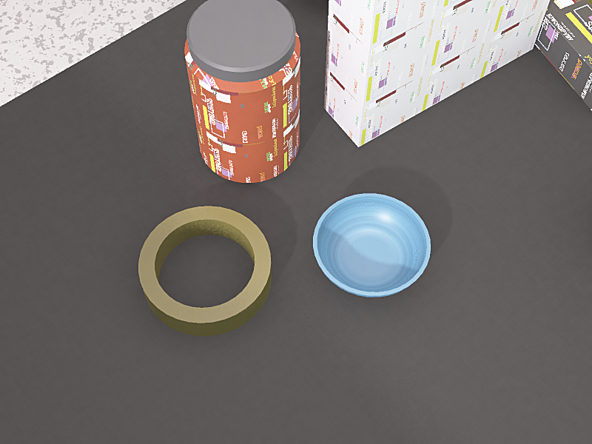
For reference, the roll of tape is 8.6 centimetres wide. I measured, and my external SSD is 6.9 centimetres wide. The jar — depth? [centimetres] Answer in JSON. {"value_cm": 52}
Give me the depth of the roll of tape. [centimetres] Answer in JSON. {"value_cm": 57.9}
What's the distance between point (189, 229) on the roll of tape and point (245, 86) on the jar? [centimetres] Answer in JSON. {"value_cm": 11.4}
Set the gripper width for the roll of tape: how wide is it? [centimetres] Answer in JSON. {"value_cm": 8.6}
